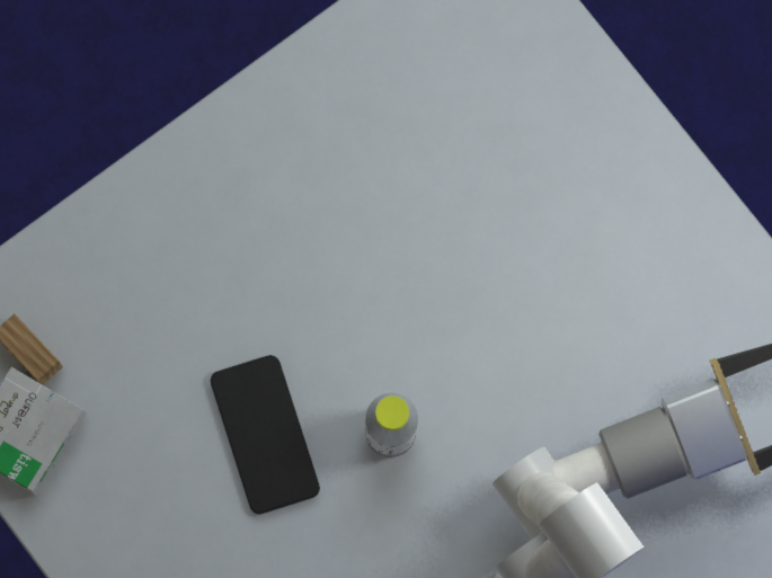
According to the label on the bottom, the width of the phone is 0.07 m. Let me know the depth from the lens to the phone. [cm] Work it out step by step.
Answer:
Actual span = 7.0 cm (as stated)
Edges: (230, 445), (298, 423)
Span in pixels = sqrt((298 - 230)^2 + (445 - 423)^2) = 71 px
Focal length: about 2500 px
Distance from the camera = focal length * actual span / span in pixels = 2500 * 7.0 / 71 = 246.5 cm
